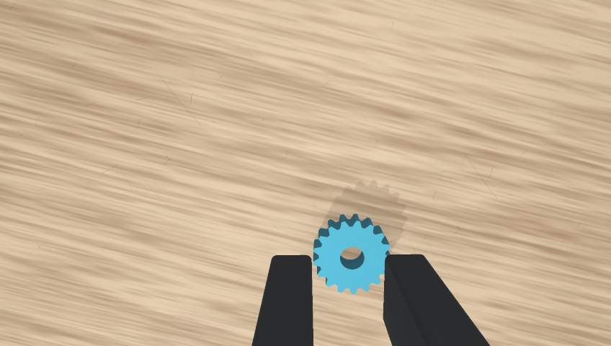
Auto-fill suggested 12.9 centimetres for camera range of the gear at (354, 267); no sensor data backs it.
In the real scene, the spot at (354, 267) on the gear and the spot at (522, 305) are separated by 10.2 centimetres, point to point.
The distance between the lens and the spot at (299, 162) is 20.3 centimetres.
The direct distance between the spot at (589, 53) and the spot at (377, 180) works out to 12.2 centimetres.
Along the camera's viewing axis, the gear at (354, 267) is 20.3 centimetres out.
